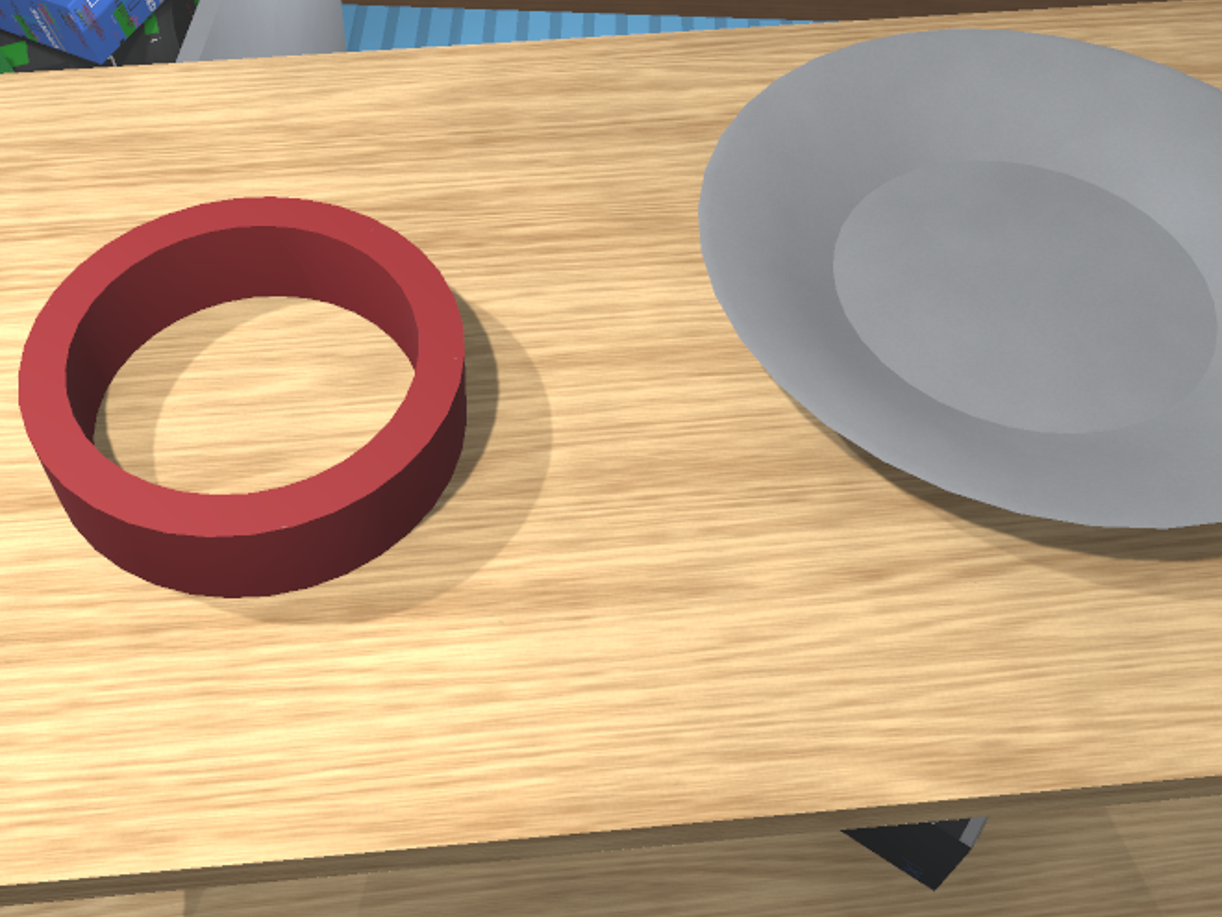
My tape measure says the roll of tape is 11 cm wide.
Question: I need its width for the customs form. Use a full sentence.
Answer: The span of the roll of tape from edge to edge is 11 cm.

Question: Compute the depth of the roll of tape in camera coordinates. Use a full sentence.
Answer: The z-distance from the camera to the roll of tape is 36.1 cm.

